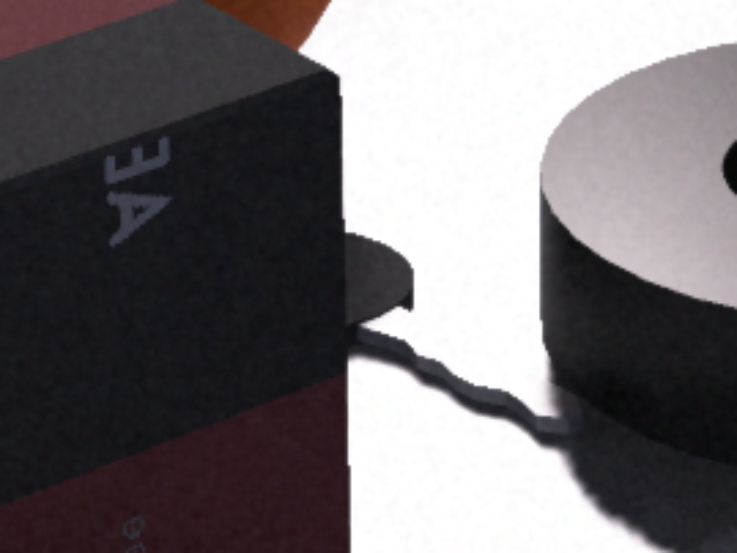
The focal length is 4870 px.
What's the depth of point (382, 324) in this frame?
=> 54.2 cm.
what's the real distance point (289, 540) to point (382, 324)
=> 8.7 cm.
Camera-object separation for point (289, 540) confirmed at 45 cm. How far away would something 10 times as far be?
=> 450 cm.
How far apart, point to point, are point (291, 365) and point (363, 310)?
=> 9.3 cm.
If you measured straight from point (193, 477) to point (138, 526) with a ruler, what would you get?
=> 0.7 cm.
